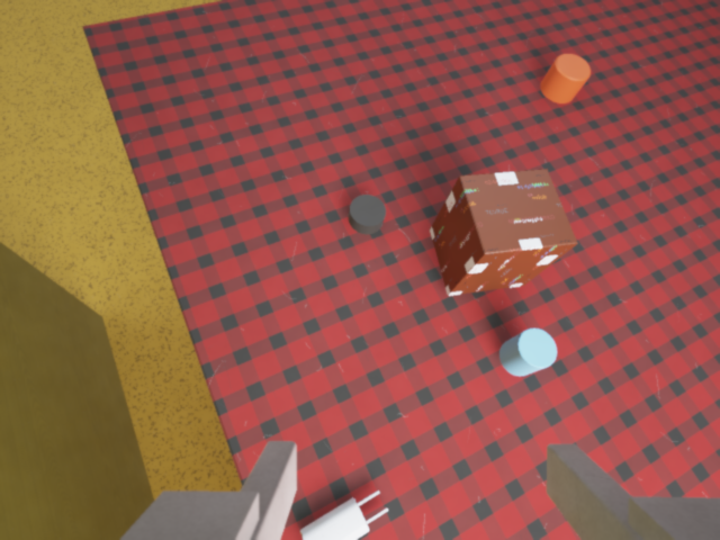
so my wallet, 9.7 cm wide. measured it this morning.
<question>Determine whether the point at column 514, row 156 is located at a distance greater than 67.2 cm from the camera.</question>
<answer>nope</answer>
